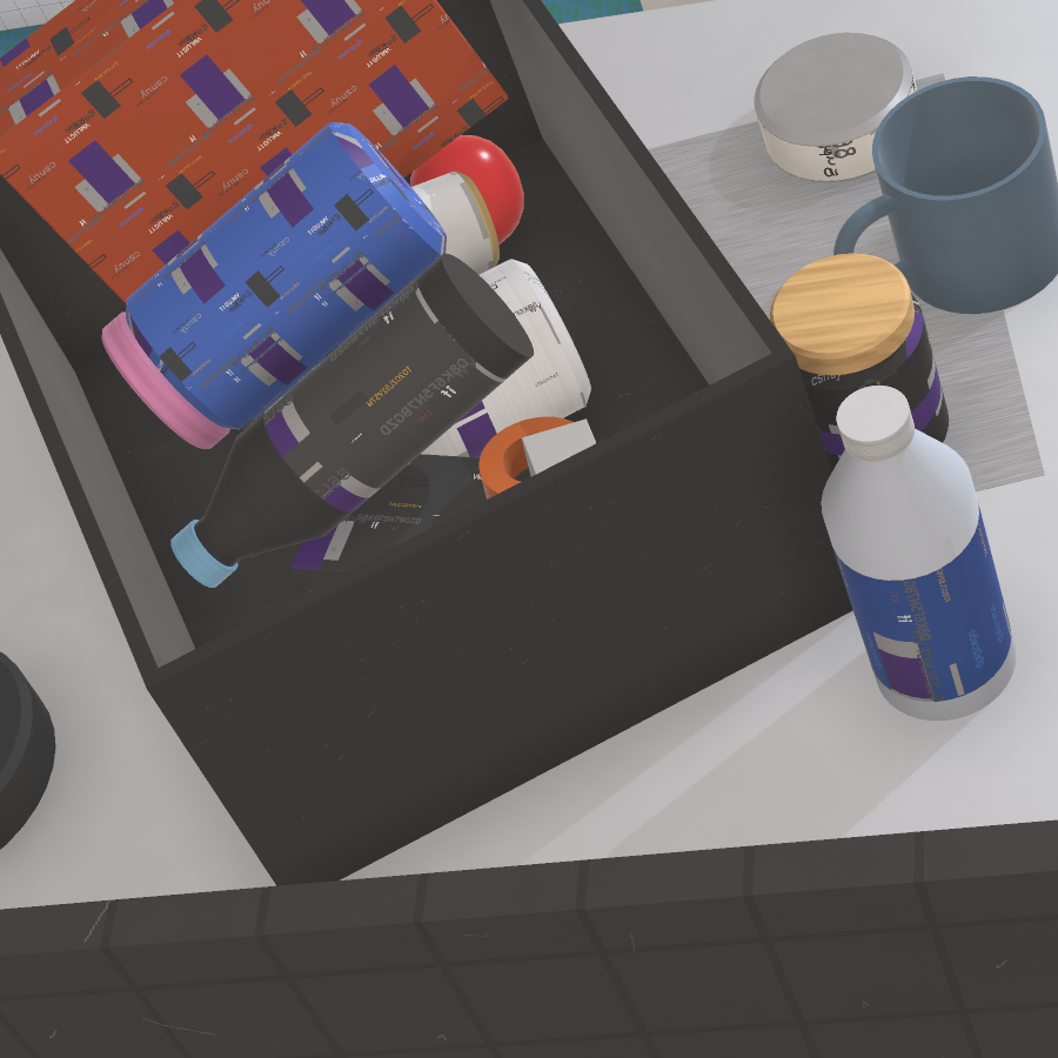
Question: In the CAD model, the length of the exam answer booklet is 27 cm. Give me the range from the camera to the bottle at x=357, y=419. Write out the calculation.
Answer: Real size: about 18.9 cm
Opposite edges: (186, 568), (498, 296)
Size in pixels = sqrt((498 - 186)^2 + (568 - 296)^2) = 414 px
Focal length: about 2840 px
Distance = focal length * real size / size in pixels = 2840 * 18.9 / 414 = 129.7 cm
